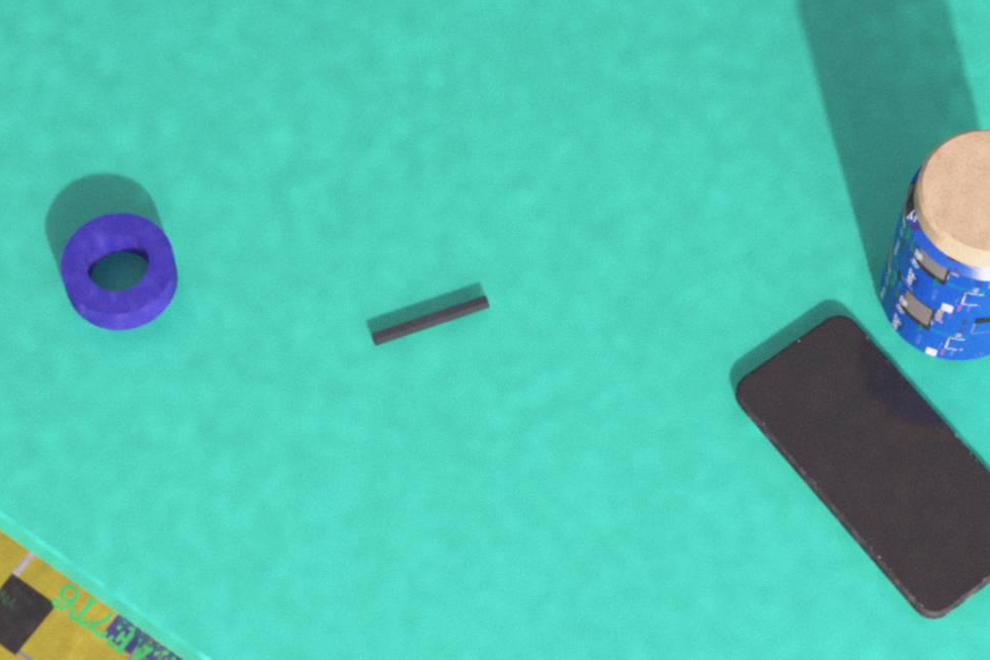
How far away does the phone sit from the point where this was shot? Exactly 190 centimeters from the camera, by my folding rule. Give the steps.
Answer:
Distance ≈ 190.0 cm (your figure)
So the depth is 190.0 cm.
